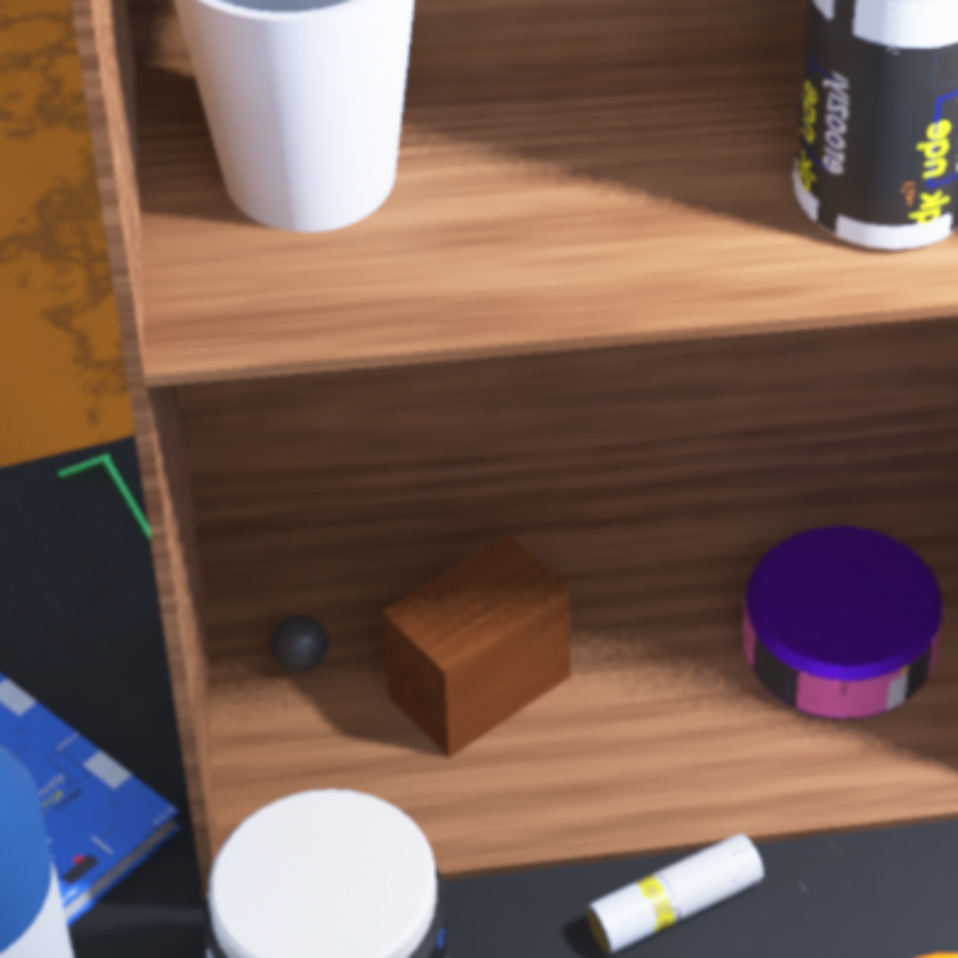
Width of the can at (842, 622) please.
8.3 centimeters
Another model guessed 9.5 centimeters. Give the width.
8.3 centimeters
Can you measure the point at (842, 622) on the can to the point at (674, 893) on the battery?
14.2 centimeters
